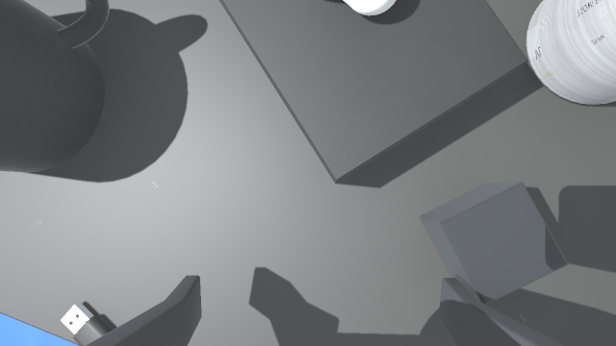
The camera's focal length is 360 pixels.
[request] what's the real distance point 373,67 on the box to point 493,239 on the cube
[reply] 9 centimeters
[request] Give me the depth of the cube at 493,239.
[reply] 15.1 centimeters
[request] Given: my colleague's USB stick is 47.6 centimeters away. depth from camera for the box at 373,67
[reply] 15.8 centimeters
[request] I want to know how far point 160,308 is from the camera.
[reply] 13.1 centimeters
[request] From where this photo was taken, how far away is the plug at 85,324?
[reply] 19.3 centimeters
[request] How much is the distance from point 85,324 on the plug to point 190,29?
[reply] 17.3 centimeters
